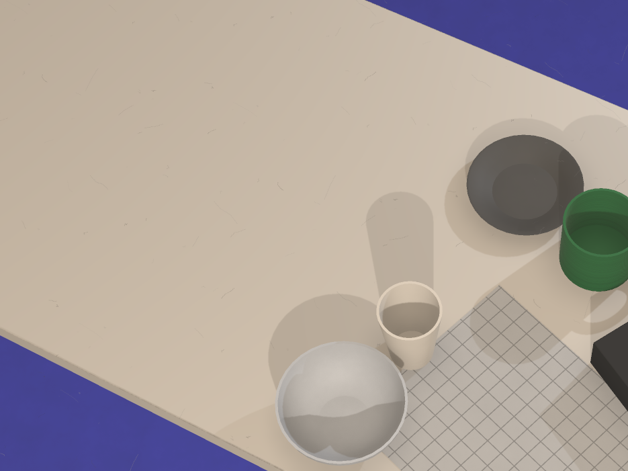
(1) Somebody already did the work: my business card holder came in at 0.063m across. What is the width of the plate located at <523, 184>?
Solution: approximately 0.13m
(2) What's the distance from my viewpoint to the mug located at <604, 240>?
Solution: approximately 2.03m
